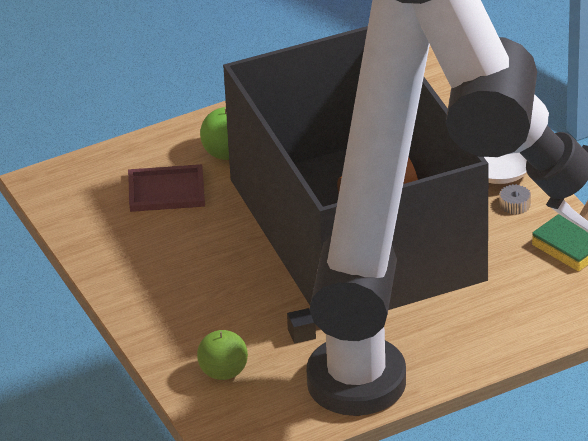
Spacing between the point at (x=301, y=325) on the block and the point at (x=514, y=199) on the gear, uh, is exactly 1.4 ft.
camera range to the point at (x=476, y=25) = 12.4 ft
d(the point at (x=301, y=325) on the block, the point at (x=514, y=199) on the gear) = 1.4 ft
